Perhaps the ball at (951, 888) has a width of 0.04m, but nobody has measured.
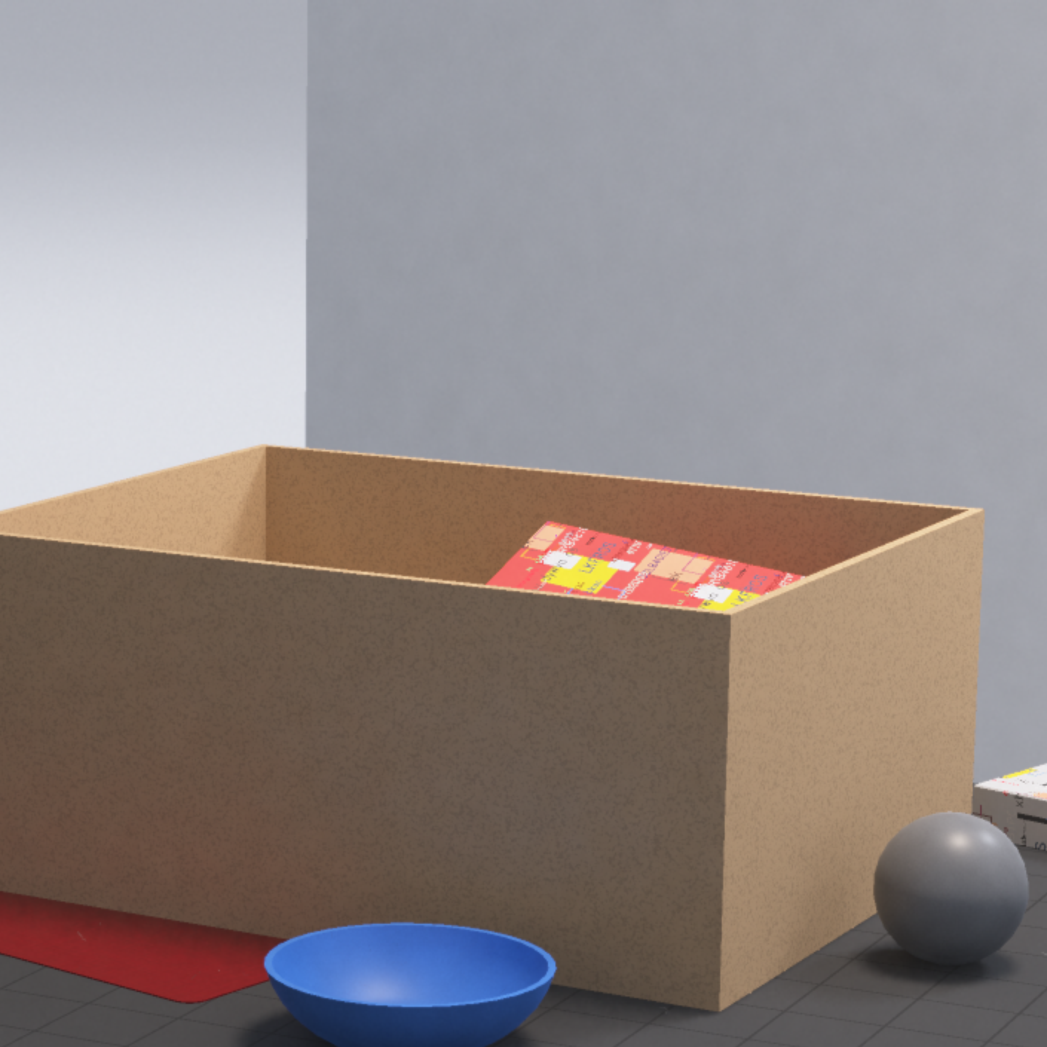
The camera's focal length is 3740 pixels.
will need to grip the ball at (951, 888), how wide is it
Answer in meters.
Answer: 0.07m
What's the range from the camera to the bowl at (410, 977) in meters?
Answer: 1.57m
